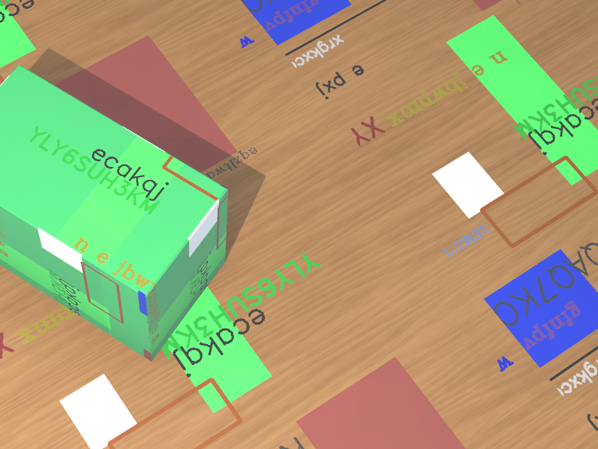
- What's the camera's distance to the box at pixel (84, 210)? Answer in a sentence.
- In camera coordinates, the box at pixel (84, 210) has a depth of 58.5 cm.
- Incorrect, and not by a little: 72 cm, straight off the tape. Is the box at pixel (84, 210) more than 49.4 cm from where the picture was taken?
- yes
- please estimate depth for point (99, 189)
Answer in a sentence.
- In camera coordinates, point (99, 189) has a depth of 72.6 cm.
